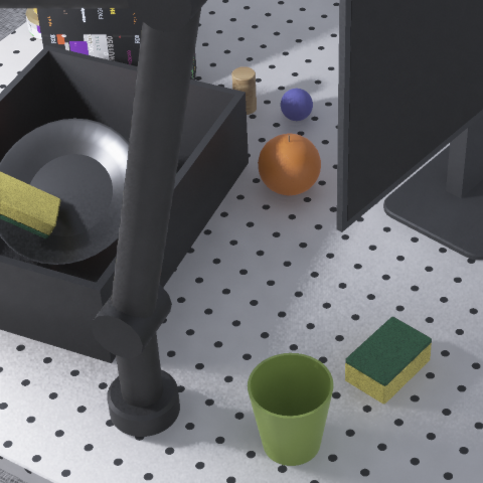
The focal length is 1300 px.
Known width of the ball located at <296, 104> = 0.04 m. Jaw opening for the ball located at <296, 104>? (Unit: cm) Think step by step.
Real size ~ 4.0 cm (your figure)
So the width is 4.0 cm.
